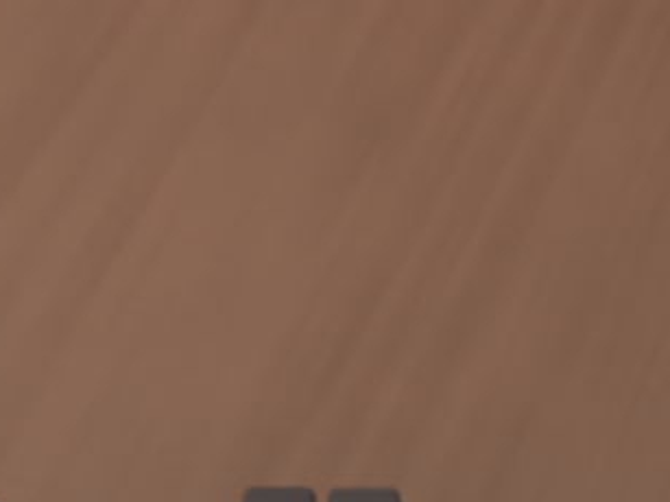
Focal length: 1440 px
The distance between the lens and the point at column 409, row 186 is 0.26 meters.
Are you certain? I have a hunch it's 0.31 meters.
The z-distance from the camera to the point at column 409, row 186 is 0.26 meters.
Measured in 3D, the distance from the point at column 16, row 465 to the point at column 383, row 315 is 0.07 meters.
